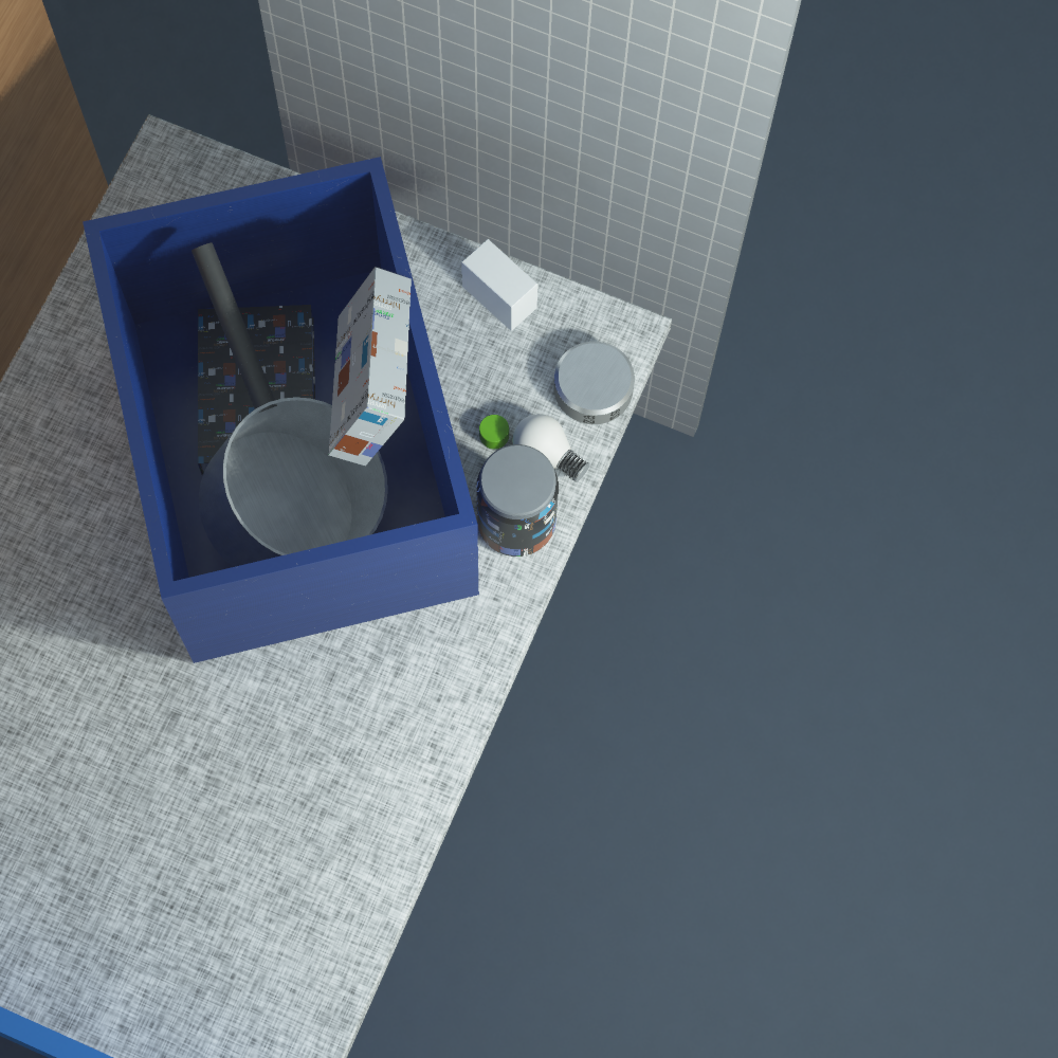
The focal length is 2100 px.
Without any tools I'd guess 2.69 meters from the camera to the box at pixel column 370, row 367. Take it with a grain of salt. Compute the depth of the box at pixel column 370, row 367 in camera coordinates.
1.97 meters
